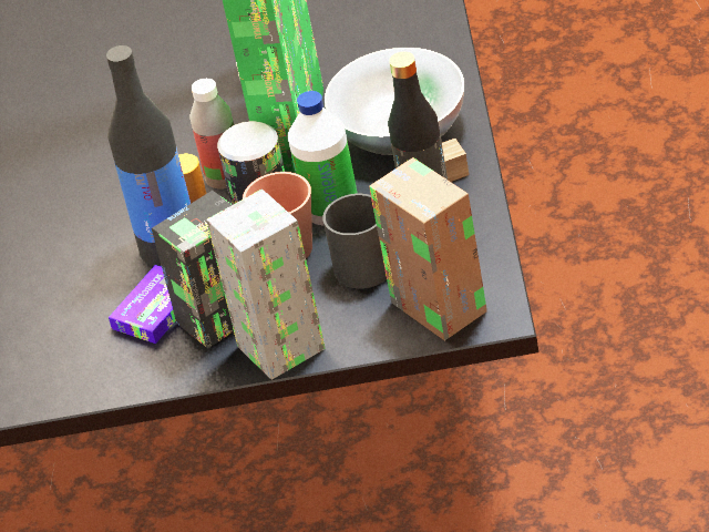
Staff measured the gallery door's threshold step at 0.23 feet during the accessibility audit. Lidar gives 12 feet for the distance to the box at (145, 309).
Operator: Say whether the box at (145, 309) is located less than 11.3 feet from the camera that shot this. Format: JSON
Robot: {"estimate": false}
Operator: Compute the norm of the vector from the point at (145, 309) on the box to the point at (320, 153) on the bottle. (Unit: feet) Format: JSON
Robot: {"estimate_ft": 1.1}
